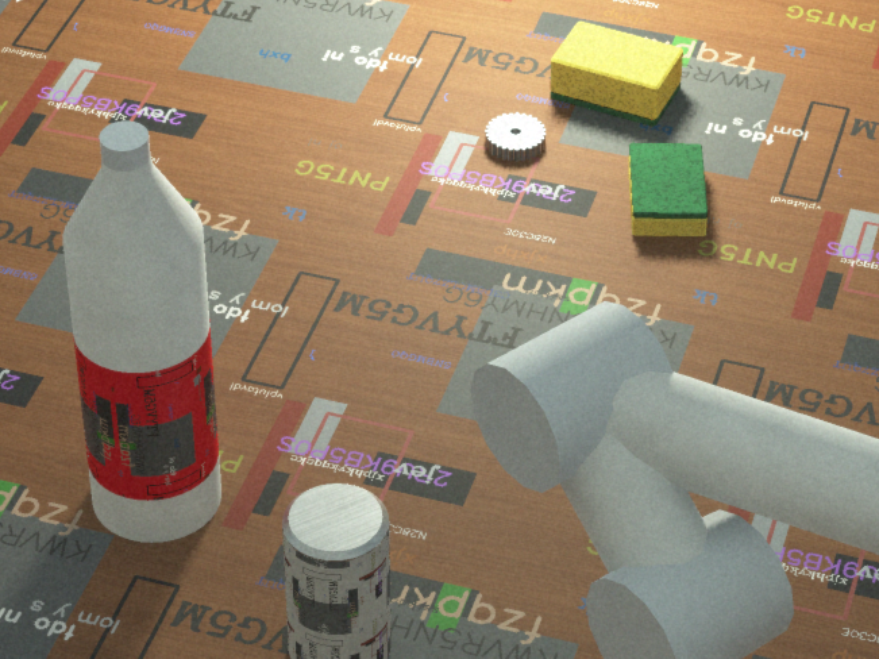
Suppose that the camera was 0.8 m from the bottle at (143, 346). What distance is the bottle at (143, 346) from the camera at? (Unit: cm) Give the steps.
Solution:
Distance ≈ 80.0 cm, as given
Answer: 80.0 cm
